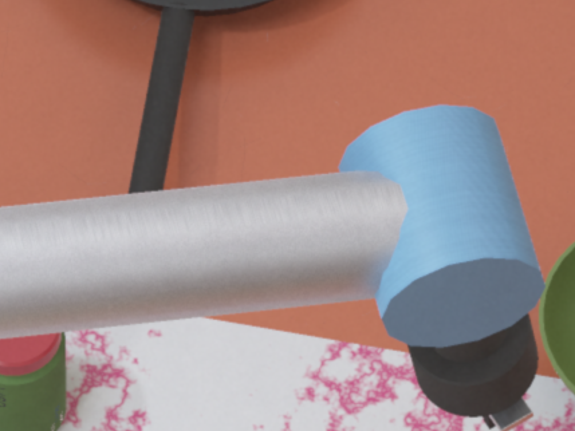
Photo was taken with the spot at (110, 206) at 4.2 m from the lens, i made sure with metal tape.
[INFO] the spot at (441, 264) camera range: 4.21 m.
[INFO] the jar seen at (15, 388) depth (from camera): 4.62 m.
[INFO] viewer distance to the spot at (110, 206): 4.2 m.
